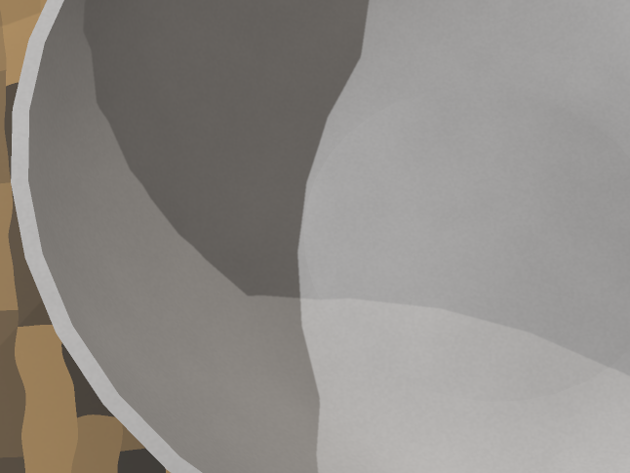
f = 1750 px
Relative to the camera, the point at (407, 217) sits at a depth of 34.5 centimetres.
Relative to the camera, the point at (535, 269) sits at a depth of 34 centimetres.
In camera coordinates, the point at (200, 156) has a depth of 34.4 centimetres.
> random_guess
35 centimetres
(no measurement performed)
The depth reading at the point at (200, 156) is 34.4 centimetres.
